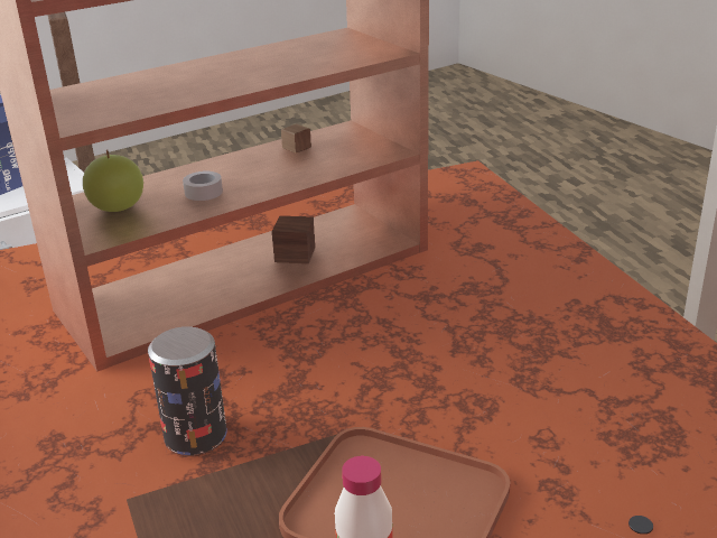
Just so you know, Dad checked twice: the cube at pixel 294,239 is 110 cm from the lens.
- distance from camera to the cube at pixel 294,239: 110 cm.
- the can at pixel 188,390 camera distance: 79 cm.
